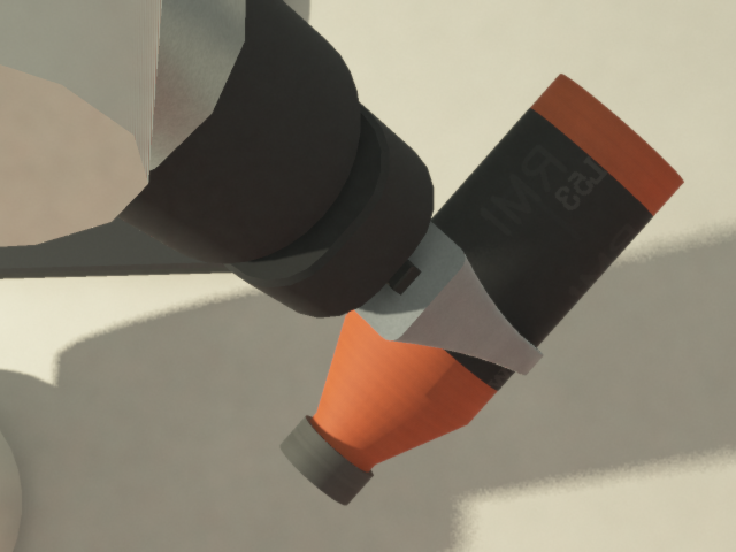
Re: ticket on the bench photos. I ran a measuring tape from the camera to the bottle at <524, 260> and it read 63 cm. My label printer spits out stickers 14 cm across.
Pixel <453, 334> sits 56 cm from the camera.
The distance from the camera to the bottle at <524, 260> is 63 cm.
